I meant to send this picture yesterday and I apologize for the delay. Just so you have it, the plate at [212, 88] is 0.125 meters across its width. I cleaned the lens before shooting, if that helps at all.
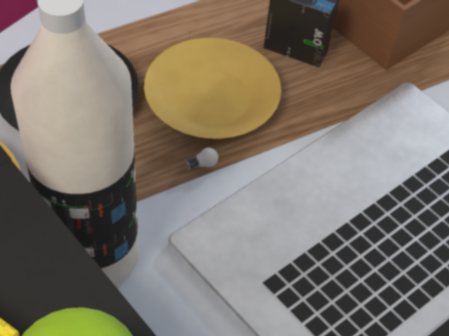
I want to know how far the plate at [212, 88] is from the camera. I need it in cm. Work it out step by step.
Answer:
Actual span = 12.5 cm, as given
Edge pixels: (144, 88), (280, 88)
Apparent span = 280 − 144 = 136 px
Focal length ≈ 860 px
Distance = focal length × actual span ÷ apparent span = 860 × 12.5 ÷ 136 = 79.0 cm
